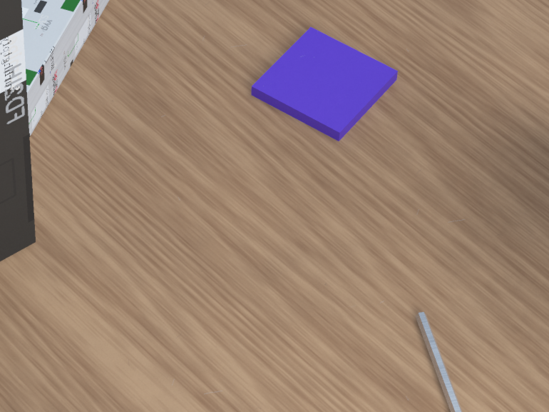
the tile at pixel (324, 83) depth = 4.2 ft
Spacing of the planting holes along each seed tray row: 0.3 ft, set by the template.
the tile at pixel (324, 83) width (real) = 0.2 ft
